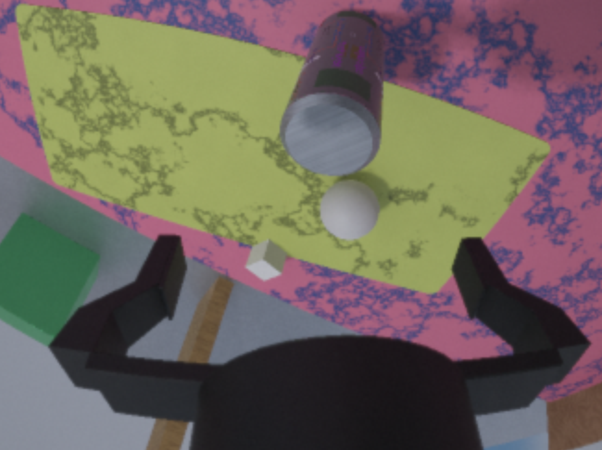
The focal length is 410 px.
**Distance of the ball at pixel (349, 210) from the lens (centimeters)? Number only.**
36.4

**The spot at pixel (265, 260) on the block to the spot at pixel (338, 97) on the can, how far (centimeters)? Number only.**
31

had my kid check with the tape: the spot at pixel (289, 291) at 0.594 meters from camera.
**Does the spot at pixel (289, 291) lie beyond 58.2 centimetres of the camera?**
yes

